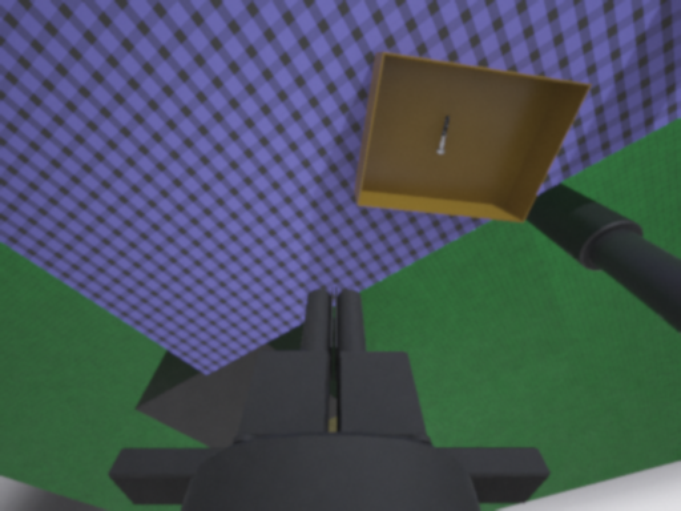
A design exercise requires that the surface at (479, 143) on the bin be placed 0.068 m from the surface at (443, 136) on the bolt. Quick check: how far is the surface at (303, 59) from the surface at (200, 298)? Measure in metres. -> Measured point to point, the surface at (303, 59) and the surface at (200, 298) are 0.39 m apart.
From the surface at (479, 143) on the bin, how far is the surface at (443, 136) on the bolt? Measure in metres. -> The direct distance between the surface at (479, 143) on the bin and the surface at (443, 136) on the bolt works out to 0.053 m.
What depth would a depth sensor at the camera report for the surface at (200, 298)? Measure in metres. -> Seen from the camera, the surface at (200, 298) lies at a depth of 0.51 m.
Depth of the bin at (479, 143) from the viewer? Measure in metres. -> The camera sees the bin at (479, 143) at a depth of 0.387 m.
